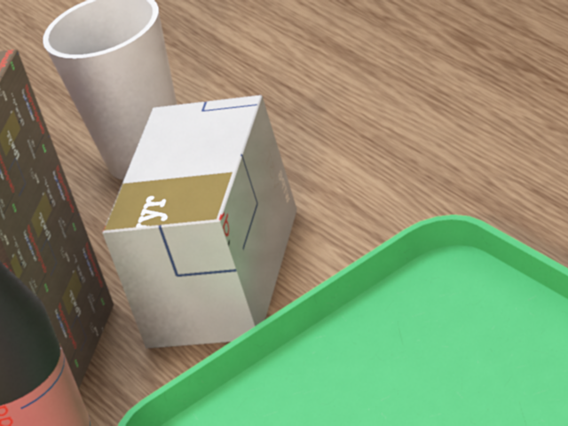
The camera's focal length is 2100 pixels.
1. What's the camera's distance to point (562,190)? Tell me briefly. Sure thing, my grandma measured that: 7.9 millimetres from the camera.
About 1191 millimetres, going by the photo. Is 7.9 millimetres a typo?
